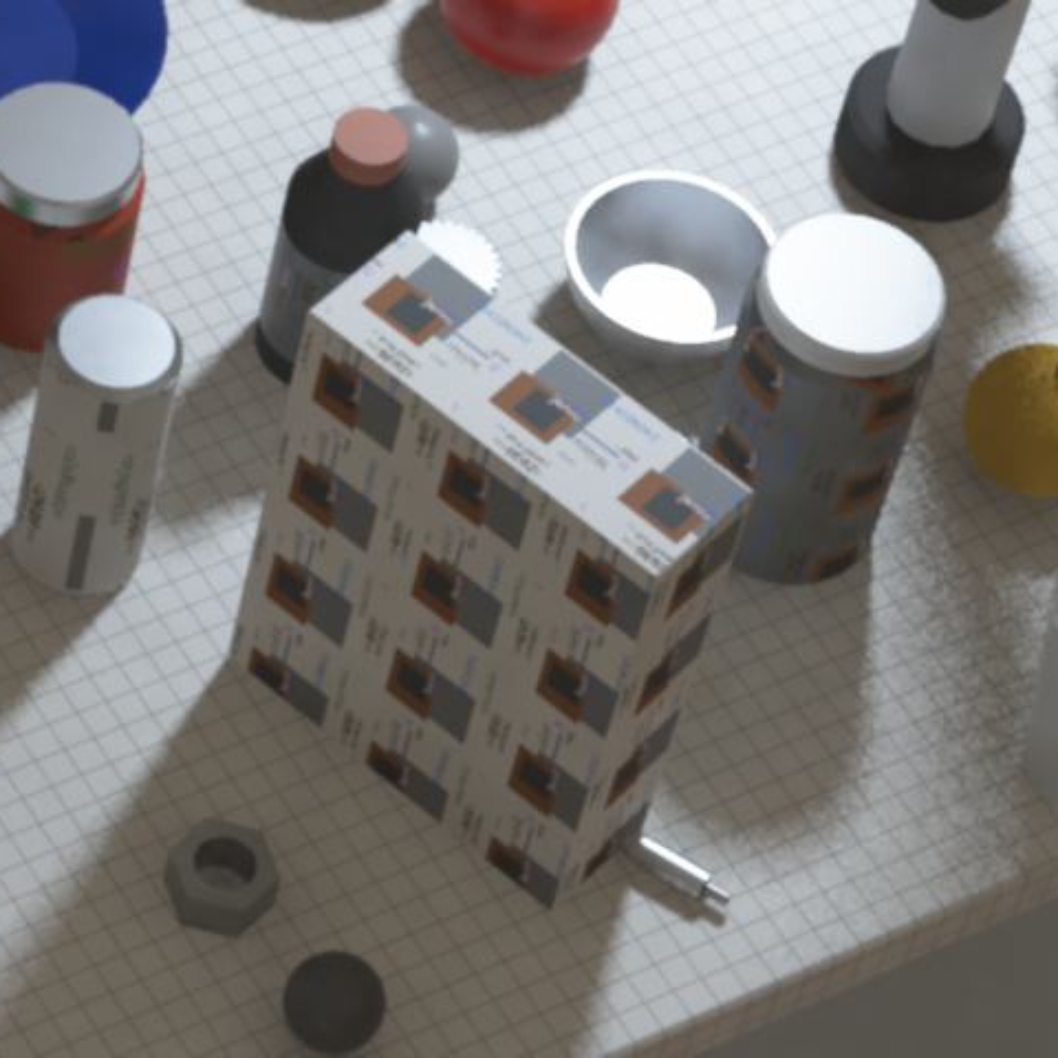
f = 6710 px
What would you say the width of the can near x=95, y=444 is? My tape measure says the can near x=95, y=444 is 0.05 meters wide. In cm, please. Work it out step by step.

Real size ≈ 5.0 cm (as stated)
So the width is 5.0 cm.
